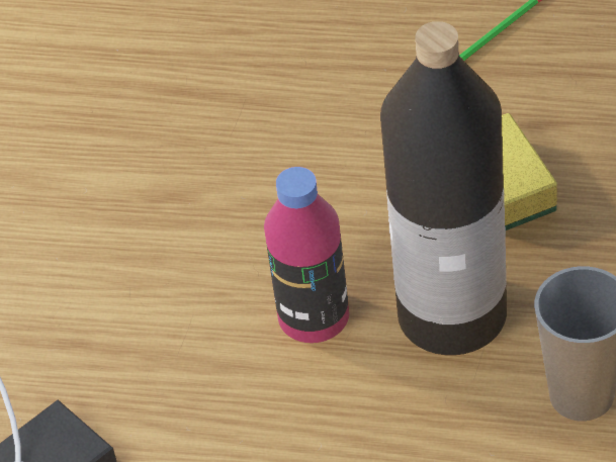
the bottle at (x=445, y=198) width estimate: 0.09m.
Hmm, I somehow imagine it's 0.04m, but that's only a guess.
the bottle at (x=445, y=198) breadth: 0.09m.
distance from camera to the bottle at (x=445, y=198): 1.74m.
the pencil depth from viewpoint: 2.09m.
